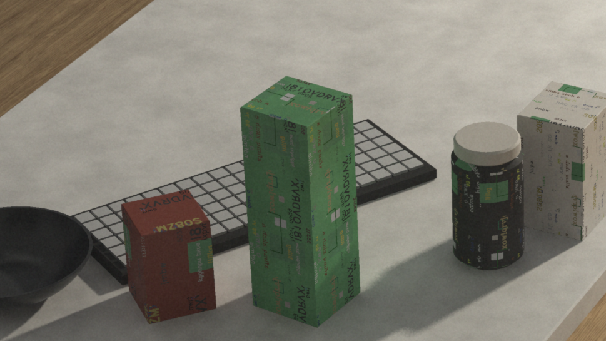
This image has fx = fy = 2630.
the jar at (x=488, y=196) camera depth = 2.46 metres.
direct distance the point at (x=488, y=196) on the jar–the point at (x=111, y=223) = 0.38 metres.
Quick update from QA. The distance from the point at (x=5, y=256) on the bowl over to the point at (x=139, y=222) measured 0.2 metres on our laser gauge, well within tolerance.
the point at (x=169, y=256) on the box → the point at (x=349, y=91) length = 0.49 metres.
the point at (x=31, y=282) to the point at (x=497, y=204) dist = 0.46 metres.
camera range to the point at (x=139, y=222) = 2.47 metres.
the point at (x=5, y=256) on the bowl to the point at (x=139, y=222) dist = 0.2 metres.
